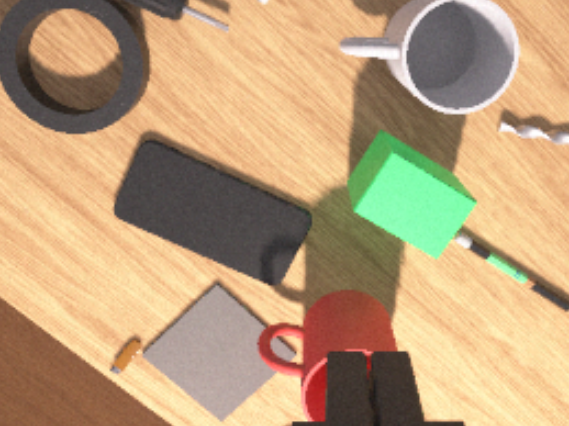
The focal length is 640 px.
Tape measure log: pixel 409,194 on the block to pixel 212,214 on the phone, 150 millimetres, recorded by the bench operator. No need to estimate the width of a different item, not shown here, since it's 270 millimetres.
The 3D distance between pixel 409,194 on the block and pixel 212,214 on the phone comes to 150 millimetres.
